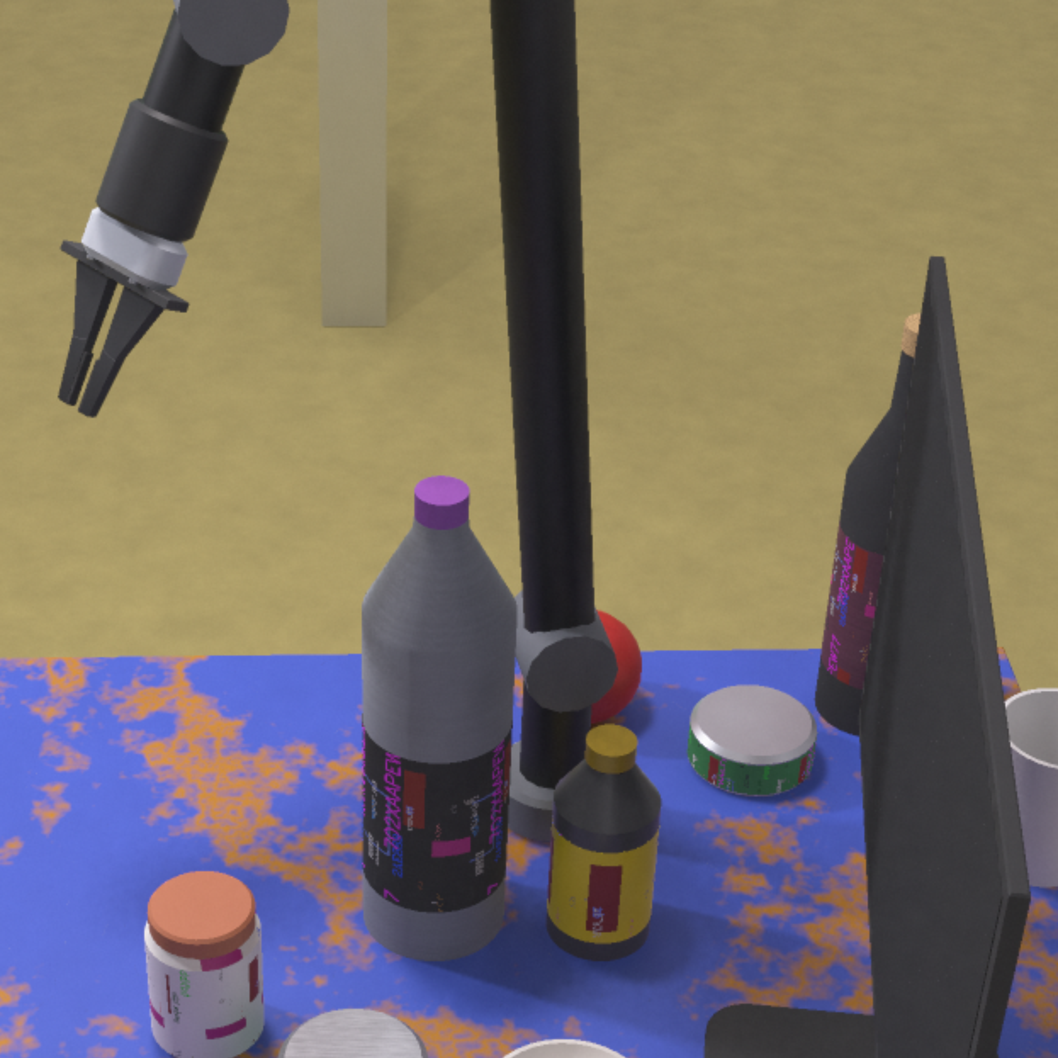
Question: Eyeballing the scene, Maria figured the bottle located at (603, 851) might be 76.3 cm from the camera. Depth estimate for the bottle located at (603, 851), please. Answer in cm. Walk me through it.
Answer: Physical span ≈ 6.2 cm
Edges: (550, 839), (655, 846)
Apparent span = √((655 − 550)² + (846 − 839)²) = 105 px
Focal length ≈ 2330 px
Depth = focal length × physical span ÷ apparent span = 2330 × 6.2 ÷ 105 = 137.6 cm
